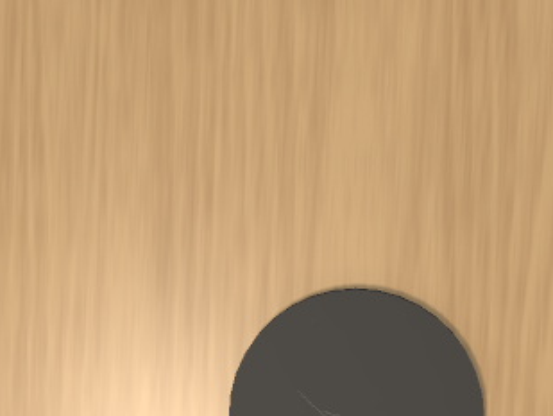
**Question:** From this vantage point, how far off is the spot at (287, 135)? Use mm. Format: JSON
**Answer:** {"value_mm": 360}

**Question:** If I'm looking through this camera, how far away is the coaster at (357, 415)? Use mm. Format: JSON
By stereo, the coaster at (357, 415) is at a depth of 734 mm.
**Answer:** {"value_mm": 734}

